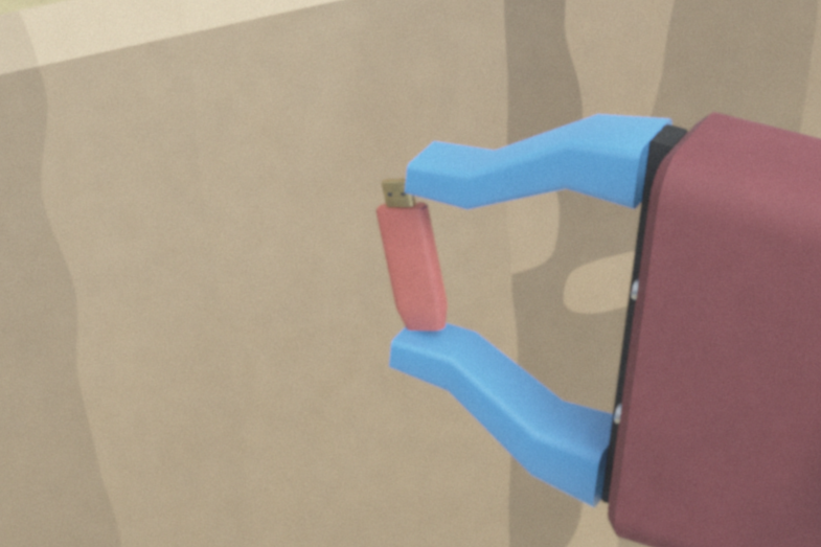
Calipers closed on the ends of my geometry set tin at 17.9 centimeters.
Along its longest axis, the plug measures 4 centimeters.
